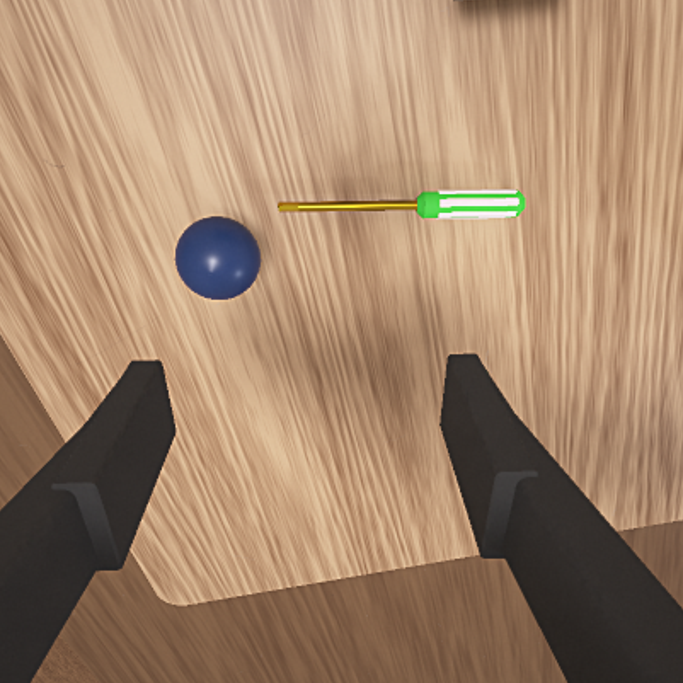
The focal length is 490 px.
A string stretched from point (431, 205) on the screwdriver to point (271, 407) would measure 153 millimetres.
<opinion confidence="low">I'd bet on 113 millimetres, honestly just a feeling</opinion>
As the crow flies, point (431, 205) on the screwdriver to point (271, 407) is 153 millimetres.
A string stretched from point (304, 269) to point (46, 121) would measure 136 millimetres.
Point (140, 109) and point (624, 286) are 264 millimetres apart.
